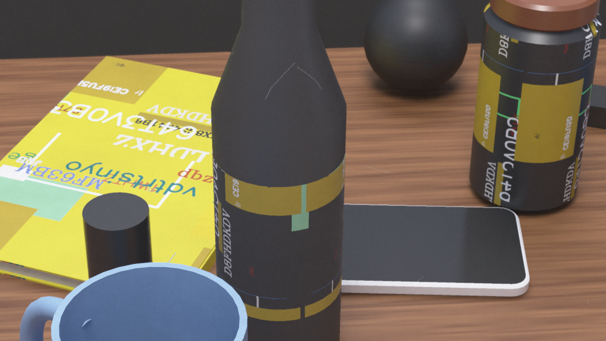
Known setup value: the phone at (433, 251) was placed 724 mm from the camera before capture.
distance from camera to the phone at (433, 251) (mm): 724
